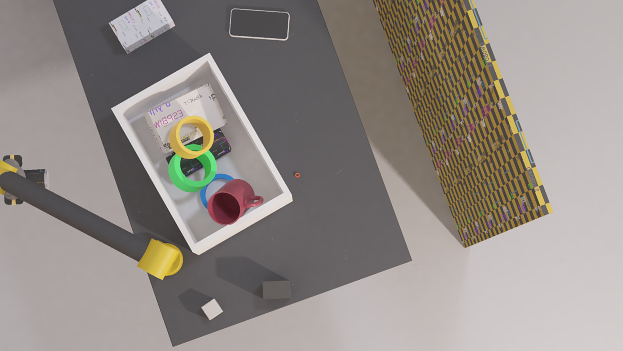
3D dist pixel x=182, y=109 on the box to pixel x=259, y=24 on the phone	0.3 meters
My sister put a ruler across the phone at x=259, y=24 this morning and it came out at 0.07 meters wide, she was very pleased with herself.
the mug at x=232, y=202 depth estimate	3.17 meters
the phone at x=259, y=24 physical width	0.07 meters
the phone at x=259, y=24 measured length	0.14 meters
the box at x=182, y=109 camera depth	3.16 meters
